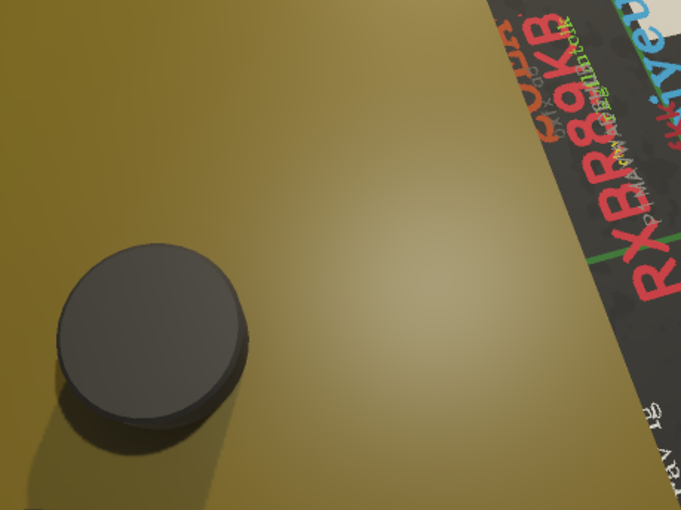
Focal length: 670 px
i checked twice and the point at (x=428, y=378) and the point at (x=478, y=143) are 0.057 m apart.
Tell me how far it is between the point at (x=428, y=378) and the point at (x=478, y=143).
I get 0.057 m.
